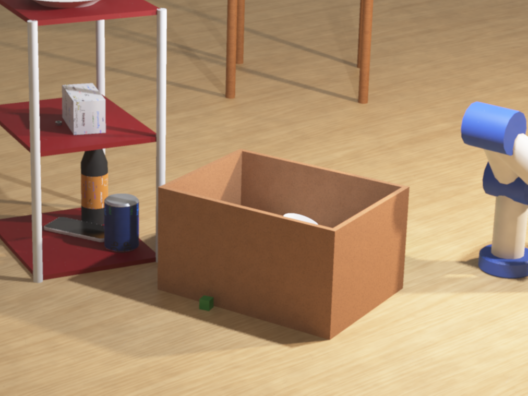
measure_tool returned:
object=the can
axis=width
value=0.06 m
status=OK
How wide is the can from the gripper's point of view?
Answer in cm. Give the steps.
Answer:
Actual span ≈ 6.0 cm, as given
There's nothing to calculate: the width is 6.0 cm.
